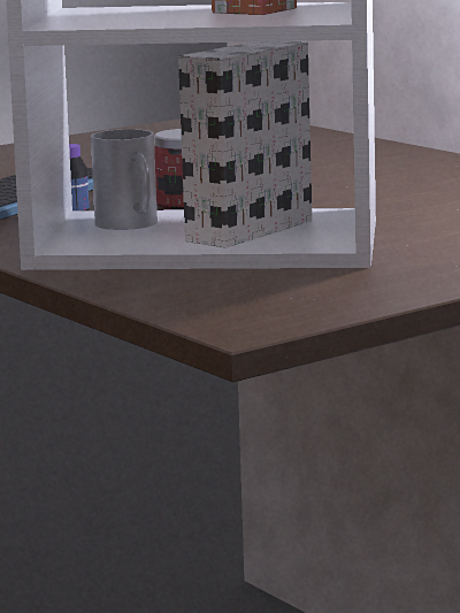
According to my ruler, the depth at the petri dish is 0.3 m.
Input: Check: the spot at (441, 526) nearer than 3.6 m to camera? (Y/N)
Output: Y
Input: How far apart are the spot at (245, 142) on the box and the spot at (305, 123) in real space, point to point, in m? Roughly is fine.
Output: The spot at (245, 142) on the box and the spot at (305, 123) are 0.1 m apart.
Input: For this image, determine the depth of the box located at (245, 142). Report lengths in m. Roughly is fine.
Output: The box located at (245, 142) is at a depth of 2.2 m.
